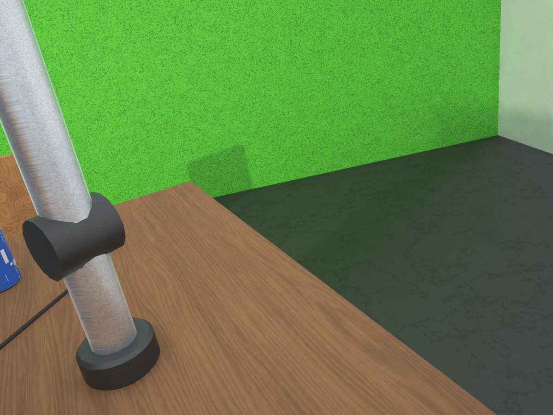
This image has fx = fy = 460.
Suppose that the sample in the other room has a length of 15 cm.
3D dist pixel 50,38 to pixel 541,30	294 cm
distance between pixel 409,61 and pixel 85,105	214 cm
